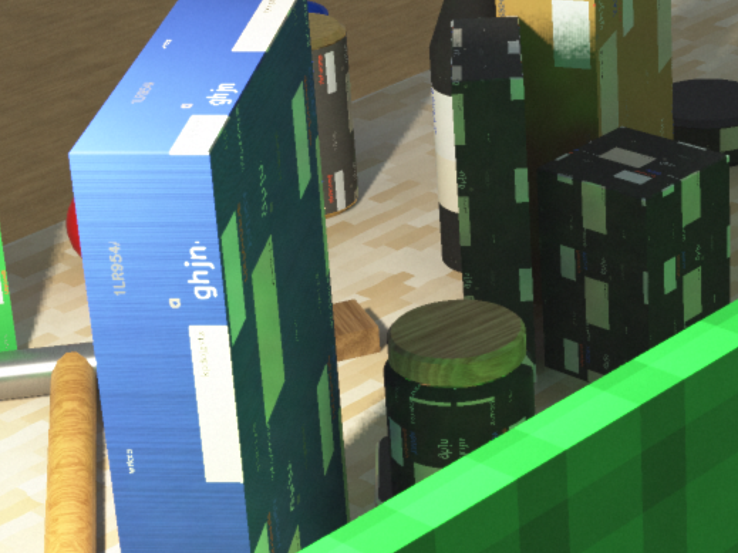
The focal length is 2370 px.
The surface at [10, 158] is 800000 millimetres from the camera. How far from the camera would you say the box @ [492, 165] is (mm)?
About 1250 millimetres
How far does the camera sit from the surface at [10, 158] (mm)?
I think there's been a mix-up: it looks like 3799 millimetres, not 800000 millimetres.
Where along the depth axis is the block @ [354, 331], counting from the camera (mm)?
About 1342 millimetres
